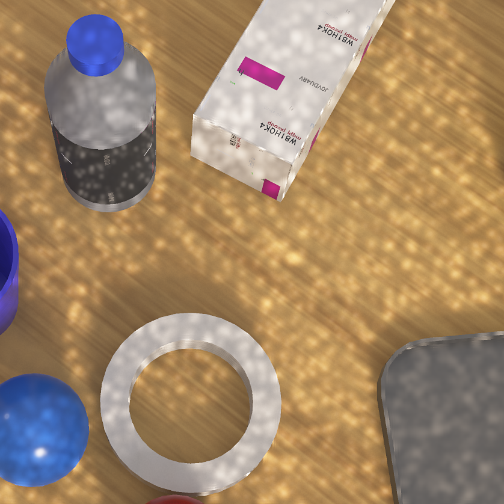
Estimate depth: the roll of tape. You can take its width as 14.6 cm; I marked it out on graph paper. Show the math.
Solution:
True size = 14.6 cm (given)
Edges: (103, 426), (278, 382)
Size in pixels = sqrt((278 - 103)**2 + (426 - 382)**2) = 180 px
Focal length ~ 1070 px
Depth = focal length * true size / size in pixels = 1070 * 14.6 / 180 = 86.8 cm
